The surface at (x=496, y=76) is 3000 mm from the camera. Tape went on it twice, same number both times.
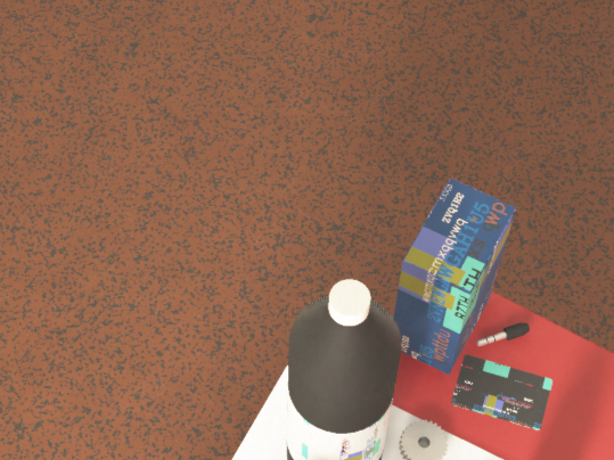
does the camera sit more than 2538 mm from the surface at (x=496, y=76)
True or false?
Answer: True
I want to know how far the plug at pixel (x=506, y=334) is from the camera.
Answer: Approx. 1730 mm
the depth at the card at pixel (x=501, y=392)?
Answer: Approx. 1704 mm
